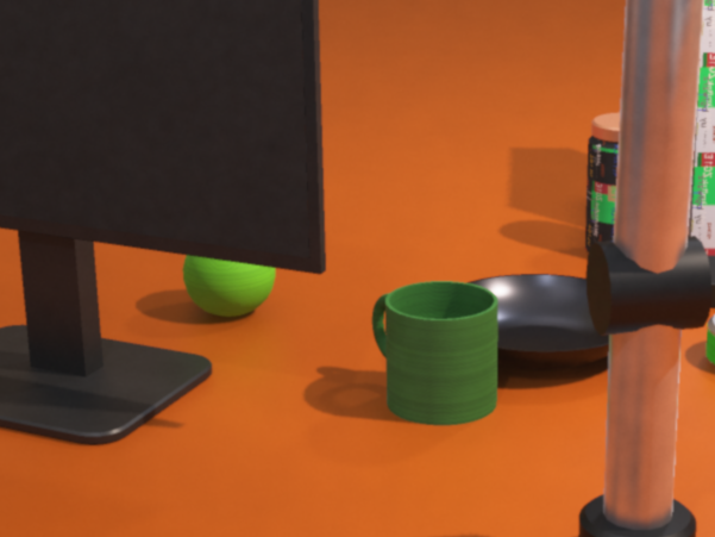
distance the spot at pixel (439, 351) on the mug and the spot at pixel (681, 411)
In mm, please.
198
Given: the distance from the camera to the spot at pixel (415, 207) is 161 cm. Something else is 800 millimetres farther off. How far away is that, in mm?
2410
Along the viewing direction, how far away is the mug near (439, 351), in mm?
1107
